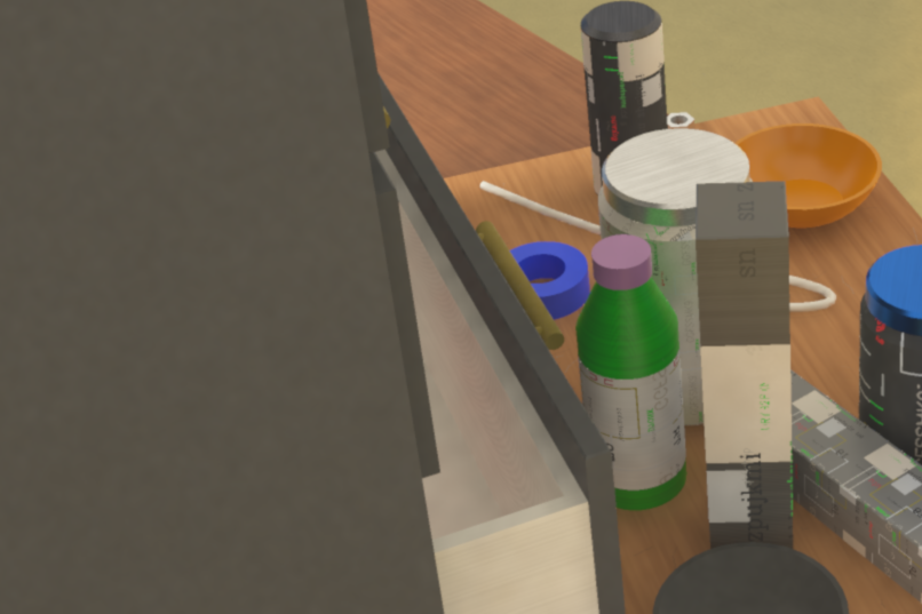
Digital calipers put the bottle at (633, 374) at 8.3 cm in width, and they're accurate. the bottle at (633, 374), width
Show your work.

Real size = 8.3 cm (your figure)
There's nothing to calculate: the width is 8.3 cm.
